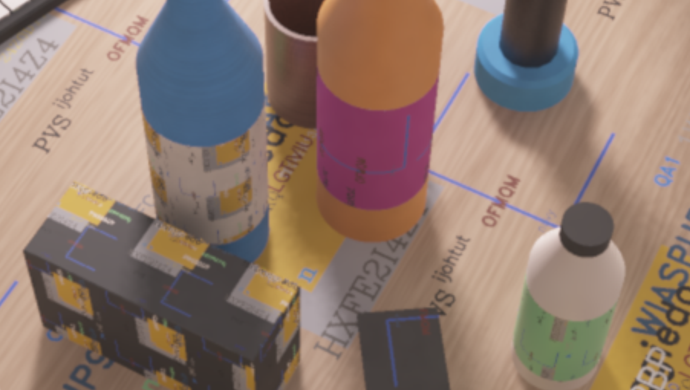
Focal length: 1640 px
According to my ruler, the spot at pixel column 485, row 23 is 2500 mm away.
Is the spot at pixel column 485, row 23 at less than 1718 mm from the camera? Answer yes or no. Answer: no
